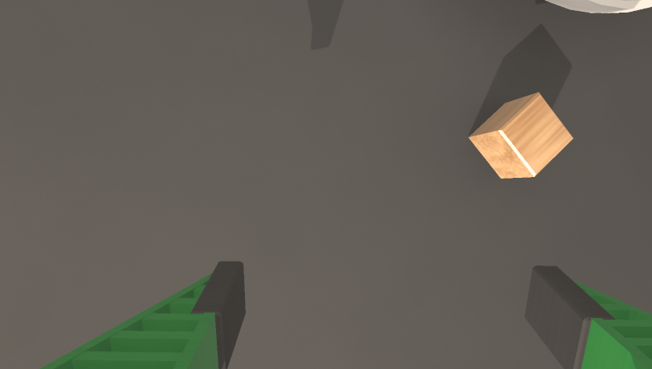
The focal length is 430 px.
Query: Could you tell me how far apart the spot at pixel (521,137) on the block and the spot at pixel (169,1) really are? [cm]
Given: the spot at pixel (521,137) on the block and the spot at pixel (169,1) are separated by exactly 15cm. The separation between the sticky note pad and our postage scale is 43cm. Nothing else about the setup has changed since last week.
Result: 15
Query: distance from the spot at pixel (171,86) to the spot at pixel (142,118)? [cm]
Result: 1.7
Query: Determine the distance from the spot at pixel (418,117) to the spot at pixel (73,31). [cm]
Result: 14.2
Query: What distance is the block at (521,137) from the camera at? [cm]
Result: 17
